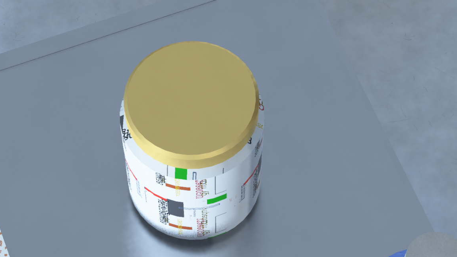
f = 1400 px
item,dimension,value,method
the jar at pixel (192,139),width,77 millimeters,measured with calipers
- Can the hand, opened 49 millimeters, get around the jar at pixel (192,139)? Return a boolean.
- false
